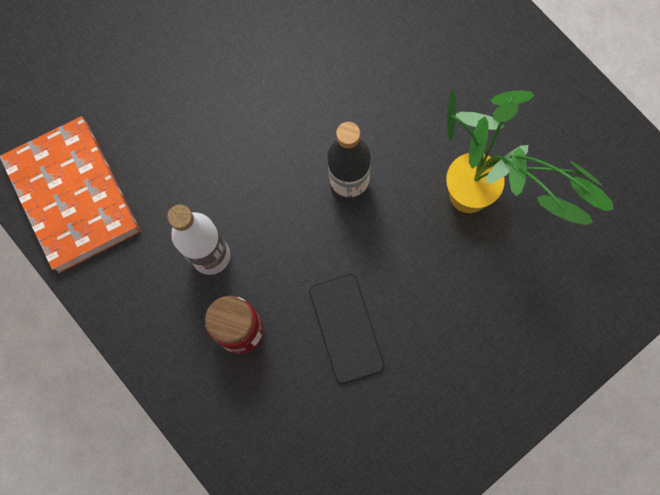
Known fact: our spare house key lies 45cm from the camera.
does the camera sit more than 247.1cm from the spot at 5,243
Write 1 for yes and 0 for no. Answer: 0
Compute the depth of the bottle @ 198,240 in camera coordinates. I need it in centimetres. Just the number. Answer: 112.5
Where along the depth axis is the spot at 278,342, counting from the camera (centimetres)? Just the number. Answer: 125.8
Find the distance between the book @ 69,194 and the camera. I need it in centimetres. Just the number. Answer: 128.9
